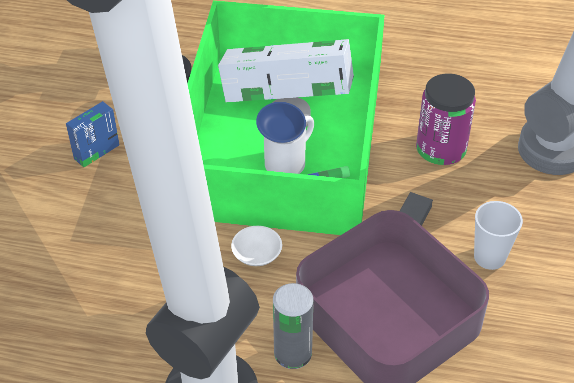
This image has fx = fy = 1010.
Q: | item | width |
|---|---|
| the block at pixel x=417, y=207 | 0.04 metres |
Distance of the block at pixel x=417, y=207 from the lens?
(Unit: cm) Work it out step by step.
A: Real size ≈ 4.0 cm (as stated)
Opposite edges: (405, 200), (428, 213)
Size in pixels = √((428 - 405)² + (213 - 200)²) = 26 px
Depth = focal length × real size / size in pixels = 1010 × 4.0 / 26 = 155.4 cm
